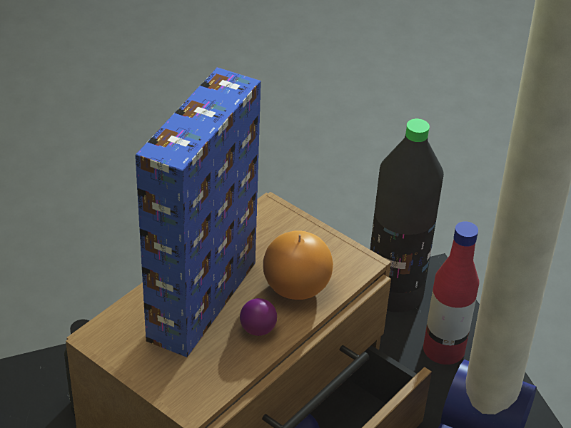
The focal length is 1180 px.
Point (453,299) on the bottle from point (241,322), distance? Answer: It comes to 0.35 m.
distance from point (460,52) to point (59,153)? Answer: Roughly 1.3 m in a straight line.
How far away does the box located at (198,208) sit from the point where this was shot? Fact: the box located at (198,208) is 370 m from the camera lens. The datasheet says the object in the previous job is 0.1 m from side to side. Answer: That 370 m doesn't fit this picture. I'd estimate 1.23 m.
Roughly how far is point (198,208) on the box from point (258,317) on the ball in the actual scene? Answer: Approximately 0.18 m.
